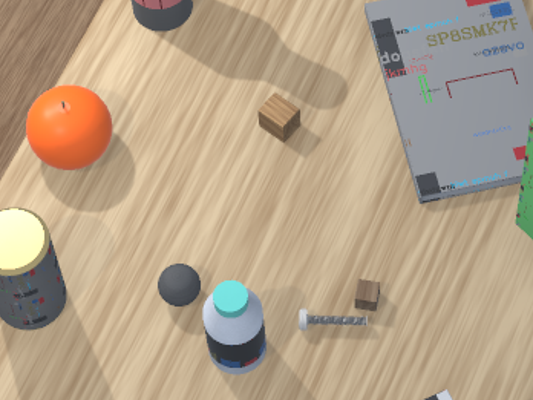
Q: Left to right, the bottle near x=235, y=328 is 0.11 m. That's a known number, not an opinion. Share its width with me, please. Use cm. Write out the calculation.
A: True span ≈ 11.0 cm (from the question)
There's nothing to calculate: the width is 11.0 cm.
